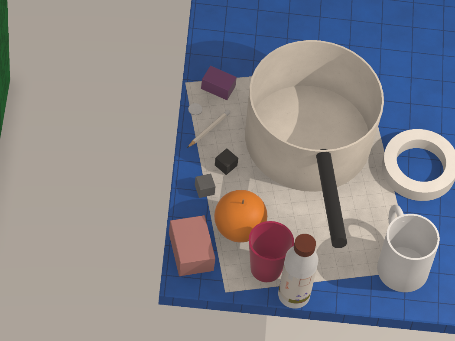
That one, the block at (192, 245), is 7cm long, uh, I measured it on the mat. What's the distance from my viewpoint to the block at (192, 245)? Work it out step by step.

Actual span = 7.0 cm, as given
Opposite edges: (185, 218), (198, 273)
Span in pixels = √((198 − 185)² + (273 − 218)²) = 57 px
Focal length ≈ 1910 px
Distance = focal length × actual span ÷ span in pixels = 1910 × 7.0 ÷ 57 = 234.6 cm
